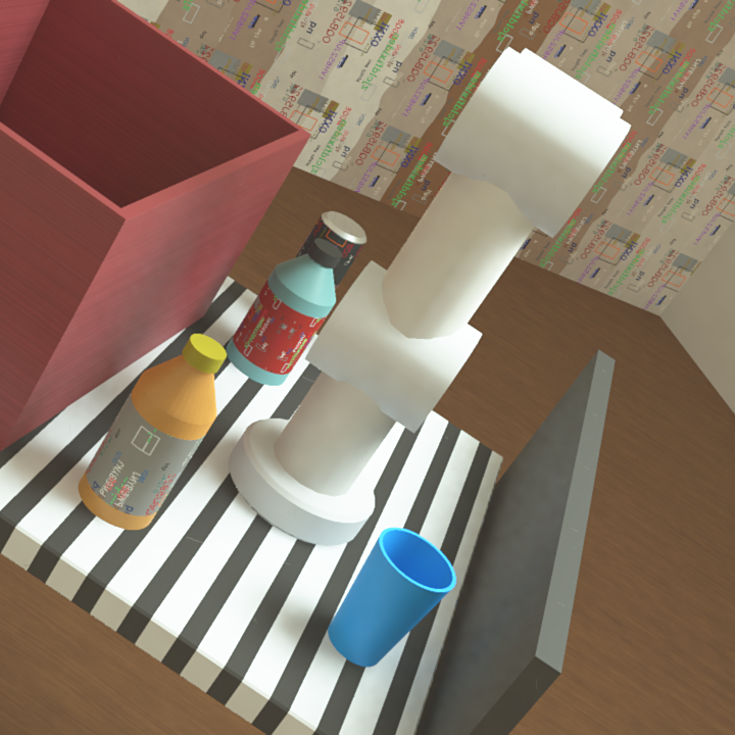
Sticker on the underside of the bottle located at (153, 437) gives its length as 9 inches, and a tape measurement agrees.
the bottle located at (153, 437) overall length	9 inches
